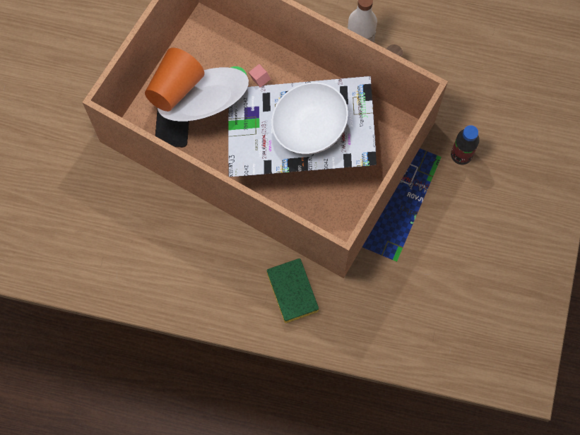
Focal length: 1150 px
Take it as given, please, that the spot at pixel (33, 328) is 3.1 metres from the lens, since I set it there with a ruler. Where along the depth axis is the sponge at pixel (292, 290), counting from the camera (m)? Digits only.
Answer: 2.35
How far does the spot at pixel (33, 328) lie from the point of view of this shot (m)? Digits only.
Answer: 3.1
